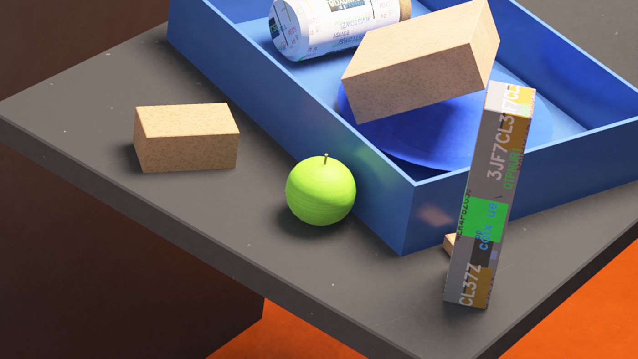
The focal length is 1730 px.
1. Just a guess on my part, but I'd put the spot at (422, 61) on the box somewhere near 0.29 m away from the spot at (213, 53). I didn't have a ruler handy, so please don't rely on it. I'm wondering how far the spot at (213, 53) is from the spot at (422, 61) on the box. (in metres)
0.24
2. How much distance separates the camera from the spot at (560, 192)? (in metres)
1.59
